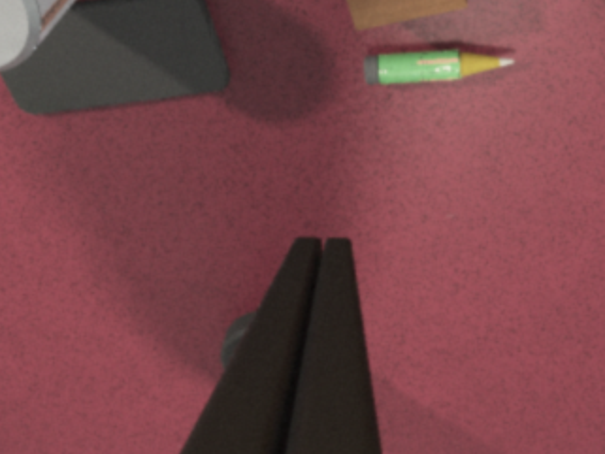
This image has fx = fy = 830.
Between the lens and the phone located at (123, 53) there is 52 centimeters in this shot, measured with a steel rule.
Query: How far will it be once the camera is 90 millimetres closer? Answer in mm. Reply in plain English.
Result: It works out to 430 millimetres.
